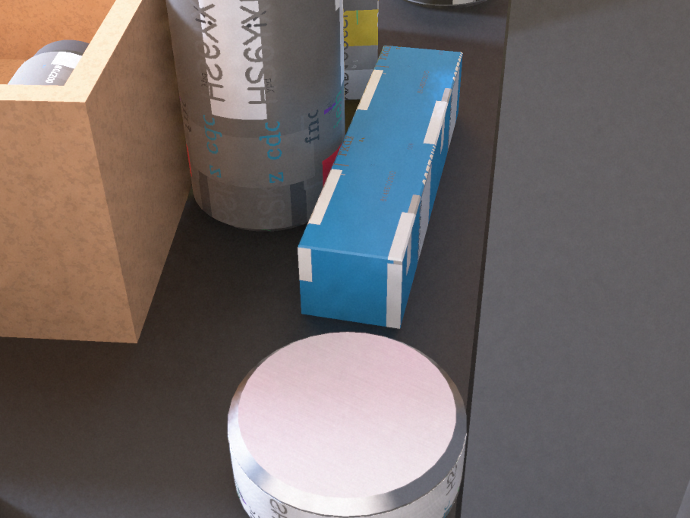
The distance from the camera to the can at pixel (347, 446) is 0.32 meters.
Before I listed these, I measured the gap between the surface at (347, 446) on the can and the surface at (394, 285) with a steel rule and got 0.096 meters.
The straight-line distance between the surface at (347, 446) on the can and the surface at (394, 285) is 0.096 meters.
